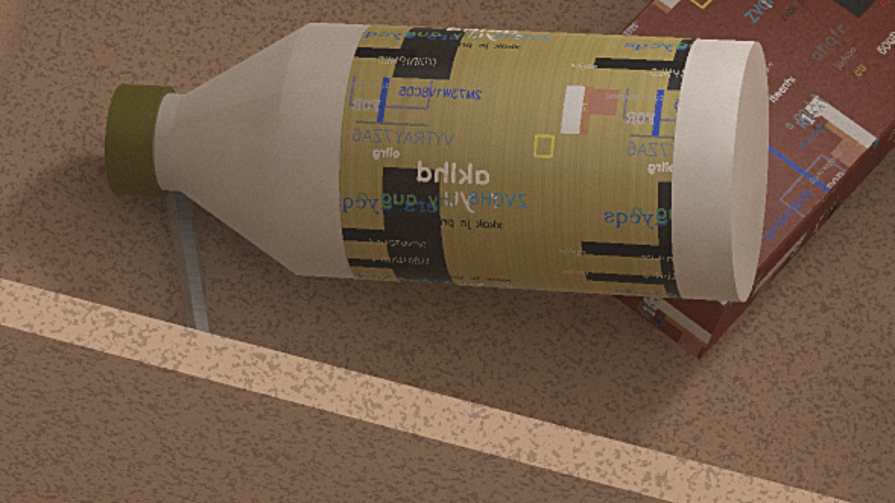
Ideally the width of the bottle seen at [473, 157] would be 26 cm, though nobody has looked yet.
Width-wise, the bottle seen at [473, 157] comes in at 6.6 cm.
